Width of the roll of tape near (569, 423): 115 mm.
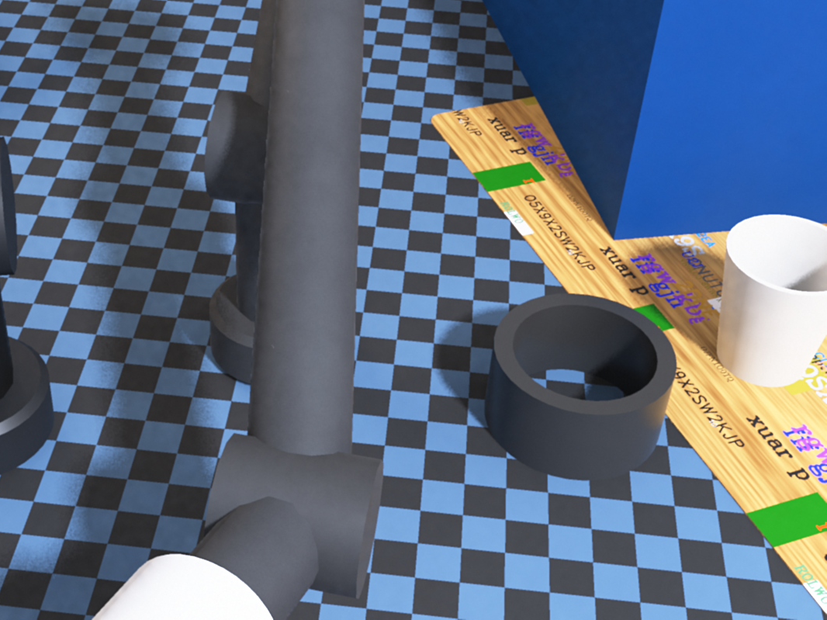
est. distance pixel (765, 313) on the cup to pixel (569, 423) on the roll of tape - 166 mm
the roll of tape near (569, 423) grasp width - 115 mm
